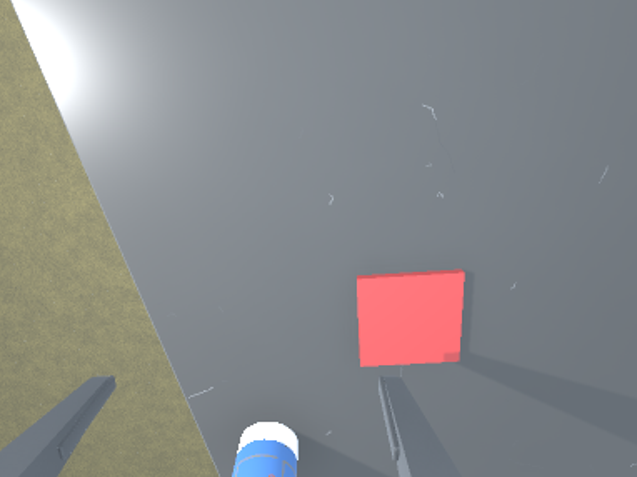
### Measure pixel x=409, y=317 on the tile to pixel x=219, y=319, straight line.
Approx. 13.1 centimetres

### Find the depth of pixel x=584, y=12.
Approx. 18.6 centimetres

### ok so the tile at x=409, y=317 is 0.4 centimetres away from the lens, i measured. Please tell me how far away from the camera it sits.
0.4 centimetres can't be right. It looks like about 25 centimetres.

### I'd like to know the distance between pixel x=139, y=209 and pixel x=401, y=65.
Approx. 17.9 centimetres

